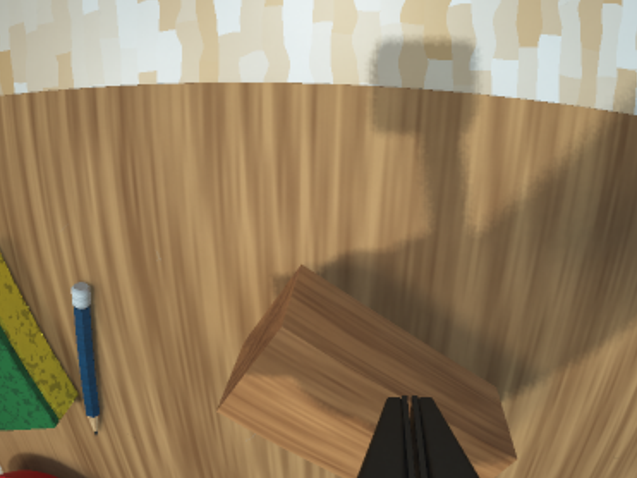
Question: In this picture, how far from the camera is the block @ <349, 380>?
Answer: 15.8 cm

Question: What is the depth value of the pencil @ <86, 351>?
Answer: 21.7 cm

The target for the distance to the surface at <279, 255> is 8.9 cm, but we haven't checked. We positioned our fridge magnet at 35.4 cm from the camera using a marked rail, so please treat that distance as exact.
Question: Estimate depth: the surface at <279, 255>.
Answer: 19.4 cm

